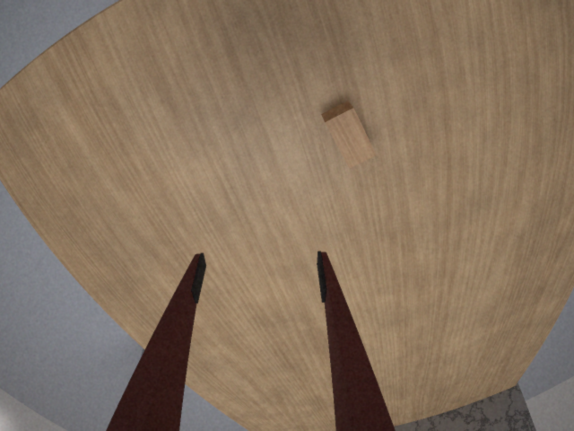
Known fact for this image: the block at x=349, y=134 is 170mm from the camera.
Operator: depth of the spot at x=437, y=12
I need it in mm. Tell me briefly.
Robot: The camera sees the spot at x=437, y=12 at a depth of 141mm.
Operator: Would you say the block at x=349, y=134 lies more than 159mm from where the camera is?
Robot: Yep
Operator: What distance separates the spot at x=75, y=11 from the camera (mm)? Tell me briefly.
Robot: The distance between the lens and the spot at x=75, y=11 is 494mm.
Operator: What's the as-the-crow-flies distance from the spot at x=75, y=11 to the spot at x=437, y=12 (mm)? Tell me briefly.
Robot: Taking depth into account, the spot at x=75, y=11 and the spot at x=437, y=12 are 720mm apart.
